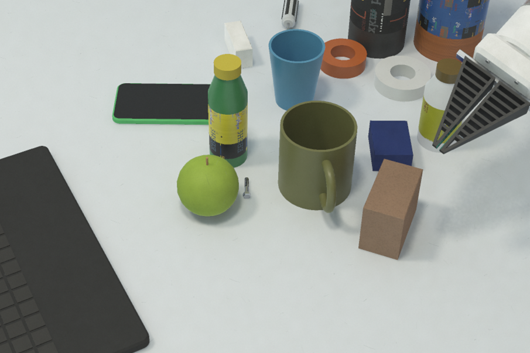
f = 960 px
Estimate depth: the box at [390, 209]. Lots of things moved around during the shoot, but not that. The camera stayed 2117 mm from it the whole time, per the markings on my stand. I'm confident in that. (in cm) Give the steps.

Depth = 211.7 cm (your figure)
No estimate is needed, so the answer is 211.7 cm.
